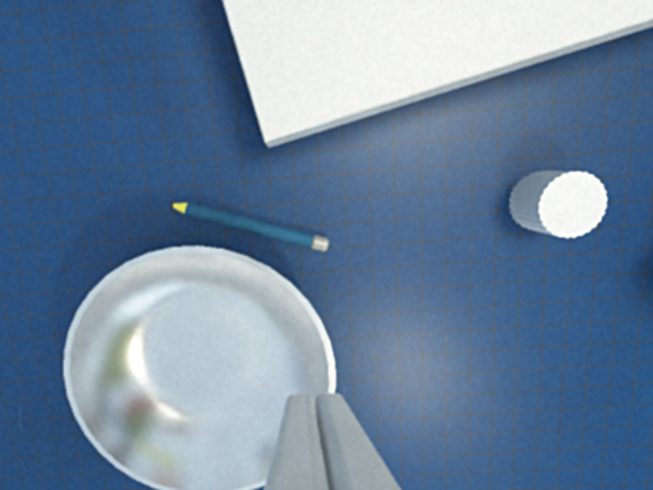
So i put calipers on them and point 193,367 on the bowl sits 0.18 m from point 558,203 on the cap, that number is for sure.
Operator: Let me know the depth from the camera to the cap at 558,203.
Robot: approx. 0.181 m
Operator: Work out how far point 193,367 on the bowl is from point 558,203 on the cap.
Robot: 0.18 m
